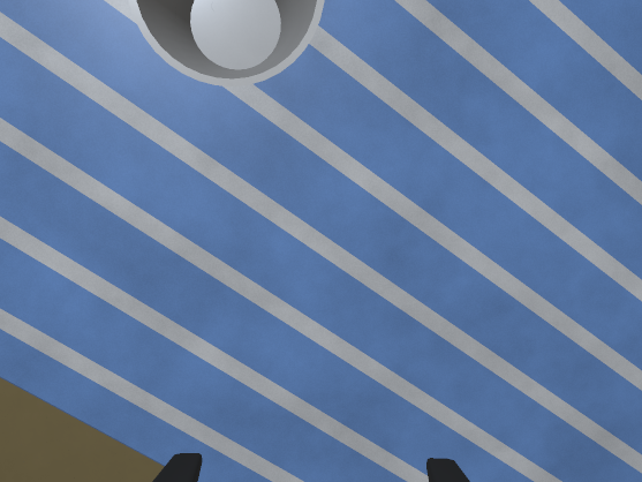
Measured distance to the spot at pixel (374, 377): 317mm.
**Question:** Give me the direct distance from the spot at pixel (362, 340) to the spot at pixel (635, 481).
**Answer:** 209mm

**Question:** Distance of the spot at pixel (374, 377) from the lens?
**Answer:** 317mm

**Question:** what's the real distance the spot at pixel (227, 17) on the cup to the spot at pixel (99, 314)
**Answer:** 167mm

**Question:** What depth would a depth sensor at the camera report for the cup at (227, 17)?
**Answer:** 266mm

